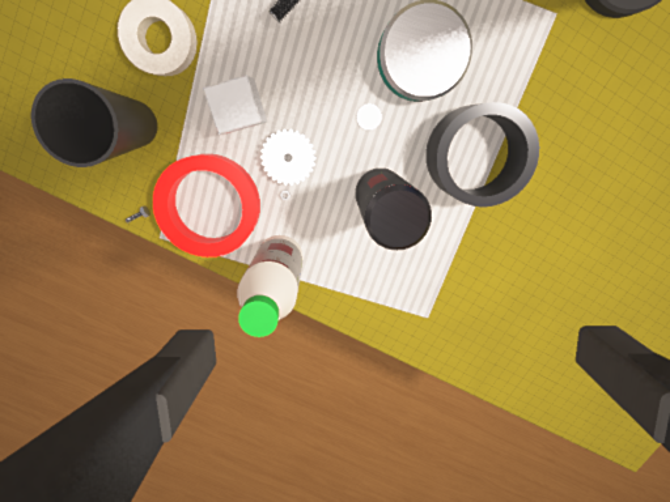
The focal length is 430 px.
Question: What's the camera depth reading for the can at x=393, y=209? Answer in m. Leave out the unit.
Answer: 0.328

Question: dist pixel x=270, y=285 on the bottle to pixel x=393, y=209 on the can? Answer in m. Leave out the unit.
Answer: 0.117

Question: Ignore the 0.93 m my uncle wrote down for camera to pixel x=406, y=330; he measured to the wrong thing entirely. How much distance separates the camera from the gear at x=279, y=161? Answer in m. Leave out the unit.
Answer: 0.433

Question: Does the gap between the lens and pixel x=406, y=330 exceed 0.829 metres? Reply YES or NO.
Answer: NO

